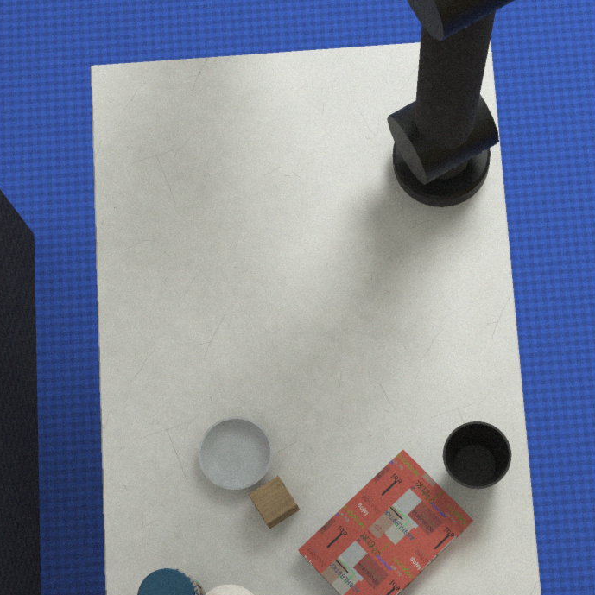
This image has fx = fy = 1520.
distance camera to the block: 6.1ft.
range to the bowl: 6.3ft.
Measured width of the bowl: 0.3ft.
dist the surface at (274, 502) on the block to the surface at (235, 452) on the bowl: 0.3ft.
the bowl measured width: 0.3ft.
